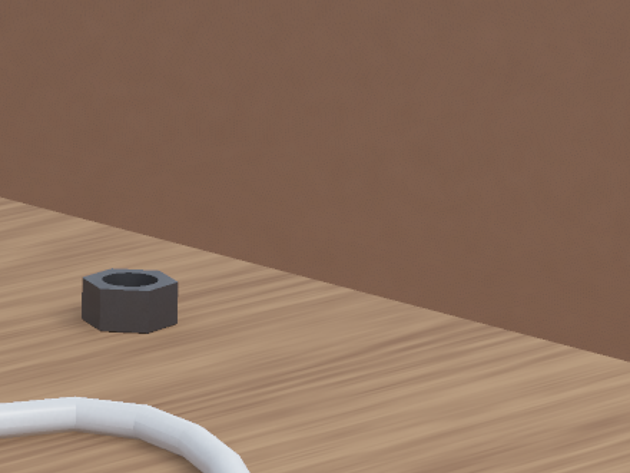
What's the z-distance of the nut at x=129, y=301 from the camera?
Its depth is about 32.4 in.
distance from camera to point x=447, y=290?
Depth: 133 in.
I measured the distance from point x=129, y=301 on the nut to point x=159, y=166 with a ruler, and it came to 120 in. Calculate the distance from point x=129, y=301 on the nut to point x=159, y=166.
I get 120 in.
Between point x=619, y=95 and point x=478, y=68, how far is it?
7 in
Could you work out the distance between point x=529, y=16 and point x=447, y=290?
It comes to 46.7 in.
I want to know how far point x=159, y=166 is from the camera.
The camera is 153.4 in from point x=159, y=166.
